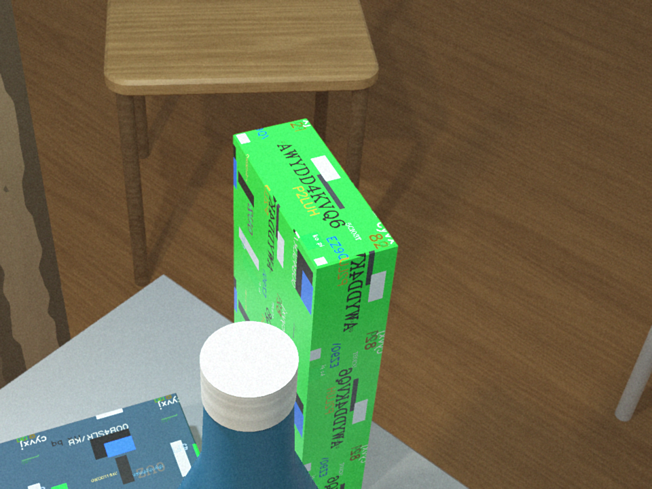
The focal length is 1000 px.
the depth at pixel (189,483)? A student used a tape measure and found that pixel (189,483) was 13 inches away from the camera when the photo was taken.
13 inches
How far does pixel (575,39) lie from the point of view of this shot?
97.3 inches
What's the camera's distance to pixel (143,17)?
63.1 inches
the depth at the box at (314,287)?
15.2 inches
